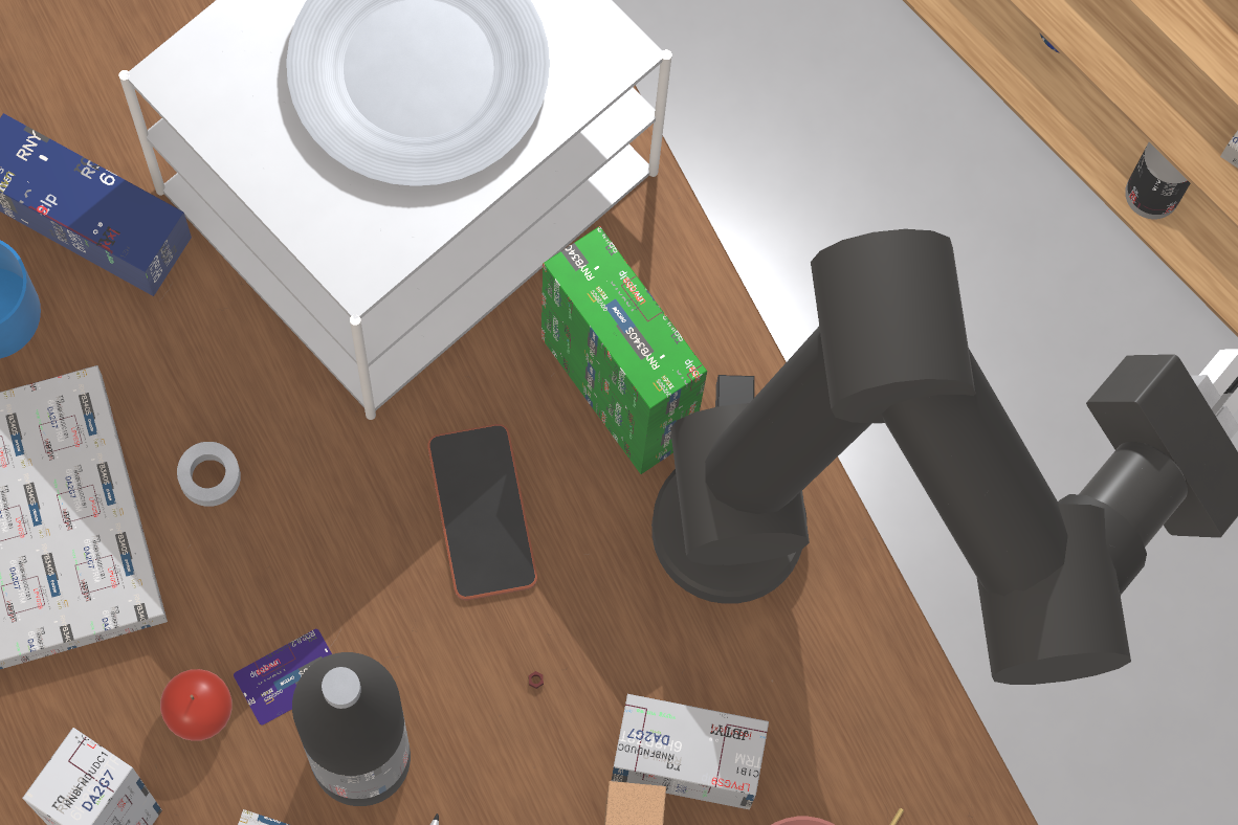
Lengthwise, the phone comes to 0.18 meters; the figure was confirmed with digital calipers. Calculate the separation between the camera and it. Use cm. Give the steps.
Real span ≈ 18.0 cm (from the question)
Edge pixels: (467, 430), (497, 593)
Span in the image = √((497 - 467)² + (593 - 430)²) = 166 px
Focal length ≈ 3050 px
Distance = focal length · real span / span in the image = 3050 · 18.0 / 166 = 330.7 cm
